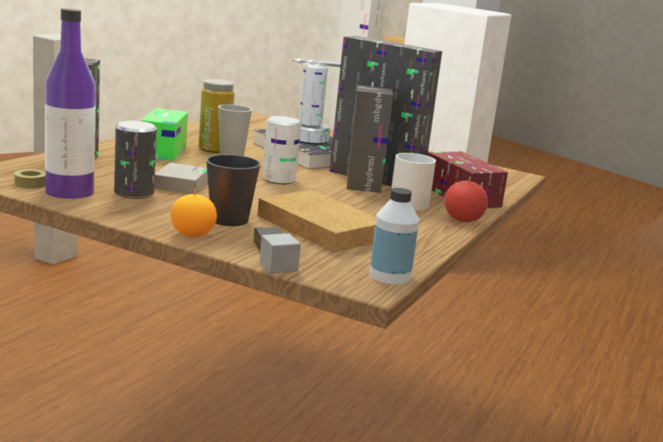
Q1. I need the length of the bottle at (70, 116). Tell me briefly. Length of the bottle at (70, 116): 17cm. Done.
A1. It's 17cm long.

